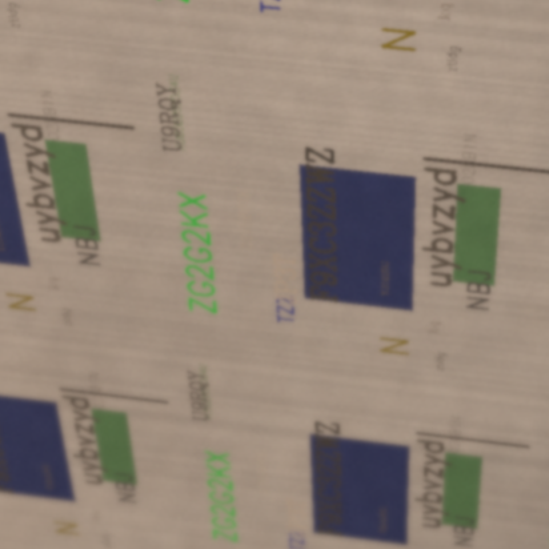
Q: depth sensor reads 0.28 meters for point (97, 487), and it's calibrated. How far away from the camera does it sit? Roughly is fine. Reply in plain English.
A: Based on your figure, 0.28 meters.
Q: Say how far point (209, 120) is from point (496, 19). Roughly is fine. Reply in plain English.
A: I get 0.04 meters.
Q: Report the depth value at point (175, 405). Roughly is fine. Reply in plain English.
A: Depth: 0.26 meters.
